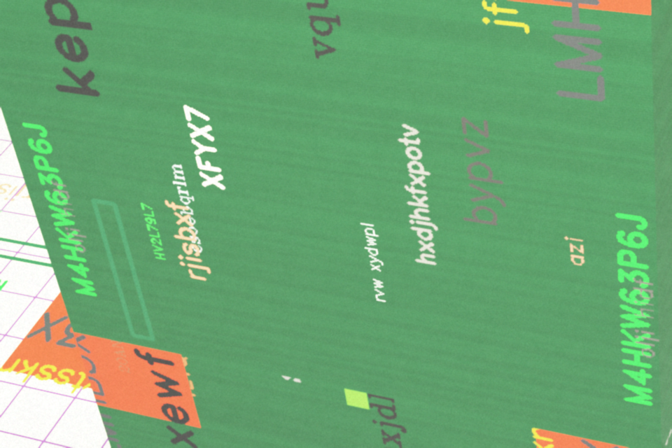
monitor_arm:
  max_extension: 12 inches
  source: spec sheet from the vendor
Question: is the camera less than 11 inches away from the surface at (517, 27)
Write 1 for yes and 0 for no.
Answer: 0

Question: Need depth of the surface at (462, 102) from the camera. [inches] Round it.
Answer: ~16 inches

